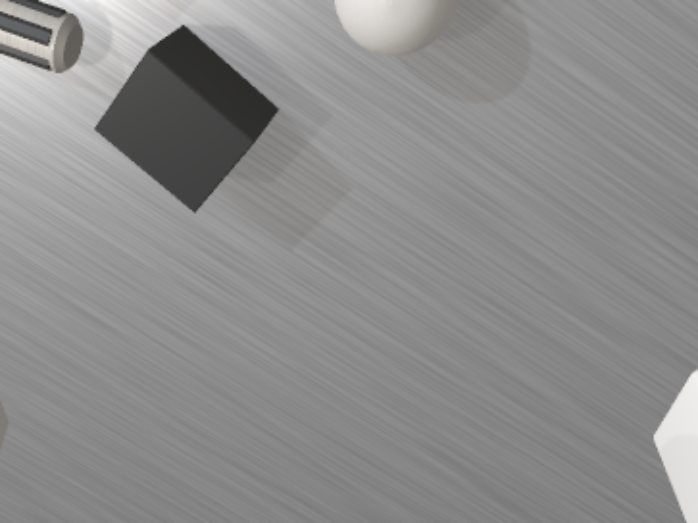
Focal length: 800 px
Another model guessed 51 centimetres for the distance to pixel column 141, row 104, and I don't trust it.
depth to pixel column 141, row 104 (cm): 29.5
